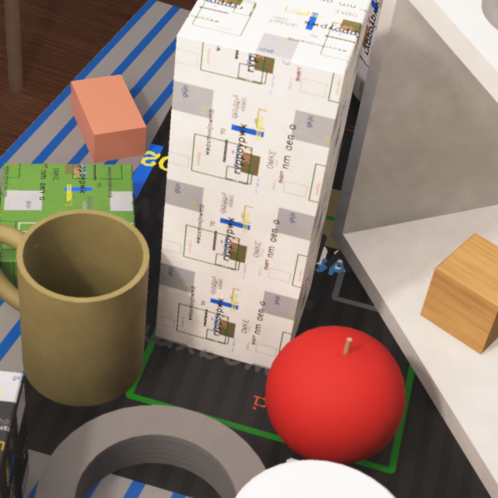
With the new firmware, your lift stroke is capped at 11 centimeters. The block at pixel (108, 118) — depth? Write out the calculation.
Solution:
True size ≈ 4.0 cm
Opposite edges: (80, 129), (135, 106)
Size in pixels = √((135 − 80)² + (129 − 106)²) = 60 px
Focal length ≈ 1080 px
Depth = focal length × true size ÷ size in pixels = 1080 × 4.0 ÷ 60 = 72.0 cm
